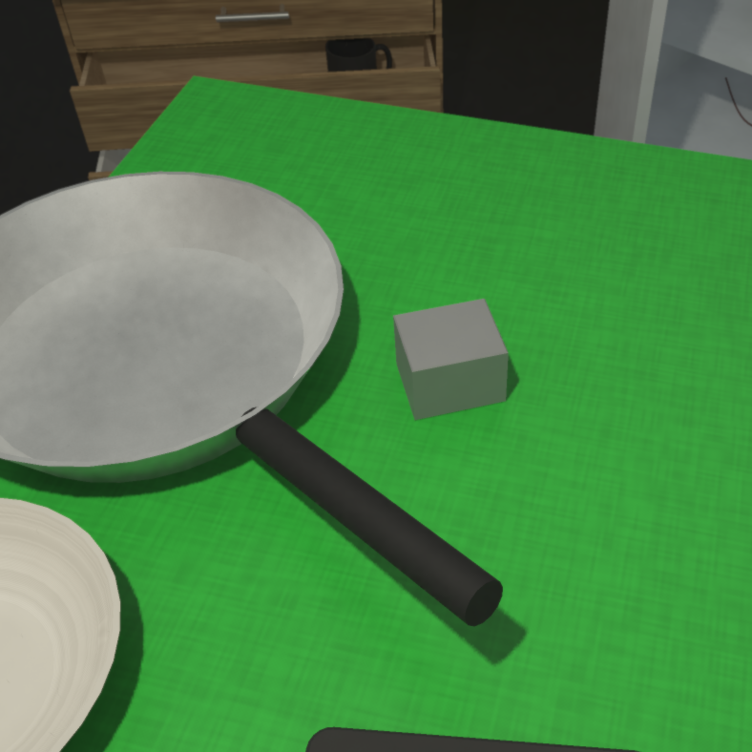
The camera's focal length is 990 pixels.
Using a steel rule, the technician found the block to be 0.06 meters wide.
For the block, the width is 0.06 meters.
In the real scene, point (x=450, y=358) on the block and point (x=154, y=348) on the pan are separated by 0.186 meters, point to point.
